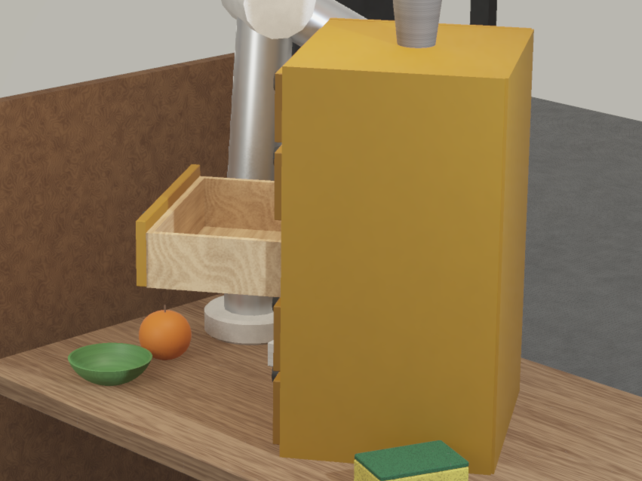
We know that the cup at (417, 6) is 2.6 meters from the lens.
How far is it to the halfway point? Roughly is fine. 1.3 meters.
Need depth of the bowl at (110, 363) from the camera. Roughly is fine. 2.9 meters.
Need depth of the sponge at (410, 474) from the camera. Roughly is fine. 2.5 meters.
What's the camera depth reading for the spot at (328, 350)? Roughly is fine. 2.6 meters.
